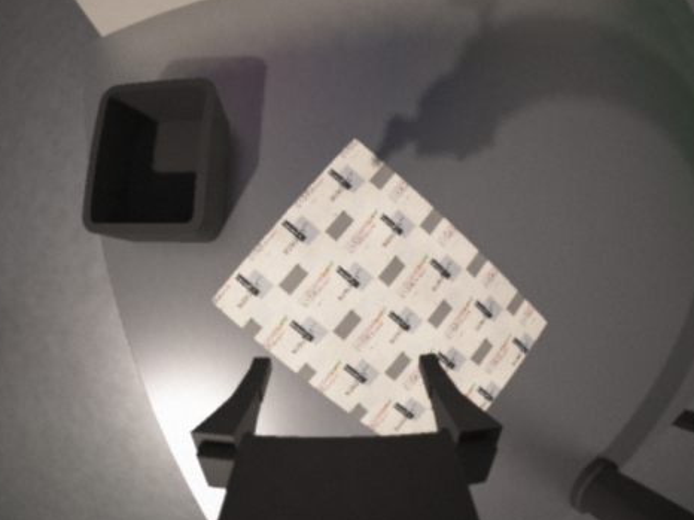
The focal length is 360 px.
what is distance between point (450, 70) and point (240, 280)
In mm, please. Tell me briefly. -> About 326 mm apart.
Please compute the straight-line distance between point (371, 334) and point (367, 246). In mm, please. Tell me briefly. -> I get 84 mm.
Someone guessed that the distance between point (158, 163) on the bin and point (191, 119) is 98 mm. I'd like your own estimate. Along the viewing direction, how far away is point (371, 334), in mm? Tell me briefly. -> About 342 mm.
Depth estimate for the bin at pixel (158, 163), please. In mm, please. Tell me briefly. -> I'd say 314 mm.
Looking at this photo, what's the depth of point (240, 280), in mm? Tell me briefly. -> The camera is 325 mm from point (240, 280).
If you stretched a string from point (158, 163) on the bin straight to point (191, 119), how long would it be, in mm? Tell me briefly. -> About 54 mm, straight-line.
